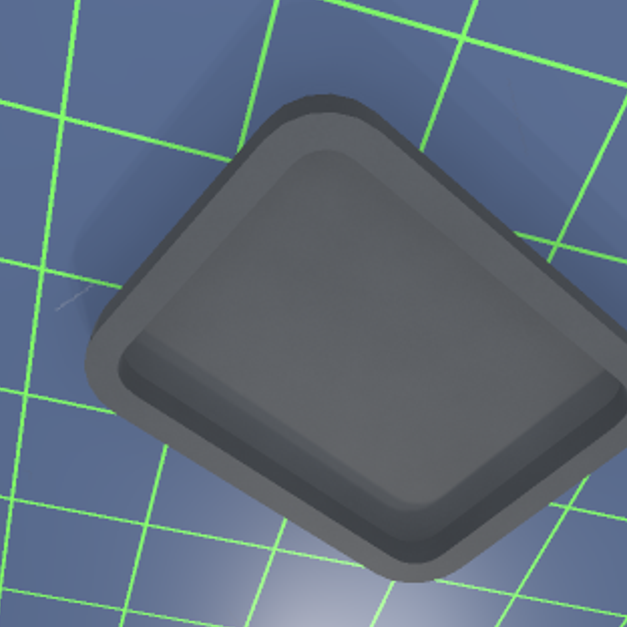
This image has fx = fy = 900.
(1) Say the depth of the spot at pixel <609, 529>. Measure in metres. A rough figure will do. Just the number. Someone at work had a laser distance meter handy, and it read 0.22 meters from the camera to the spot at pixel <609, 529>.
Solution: 0.22
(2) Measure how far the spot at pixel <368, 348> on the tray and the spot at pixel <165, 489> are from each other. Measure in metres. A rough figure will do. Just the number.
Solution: 0.06
